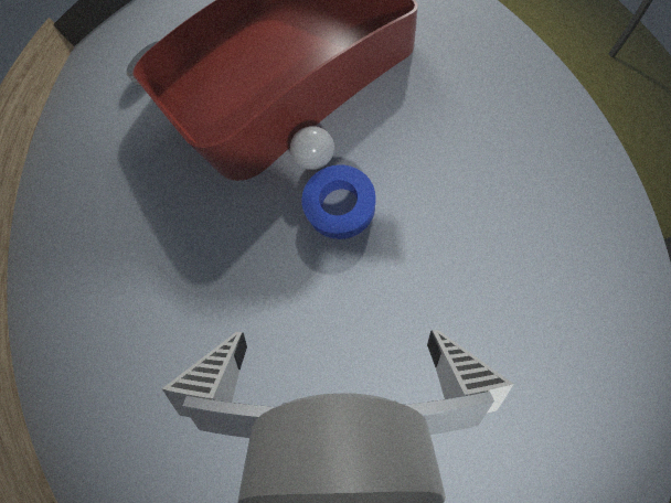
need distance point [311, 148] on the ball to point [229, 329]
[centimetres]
around 17.4 cm
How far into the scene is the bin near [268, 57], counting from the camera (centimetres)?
around 30.1 cm
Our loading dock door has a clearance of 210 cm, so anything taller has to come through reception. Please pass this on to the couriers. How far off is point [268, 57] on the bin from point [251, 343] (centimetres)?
around 34.1 cm
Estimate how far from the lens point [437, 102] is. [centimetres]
around 25.9 cm
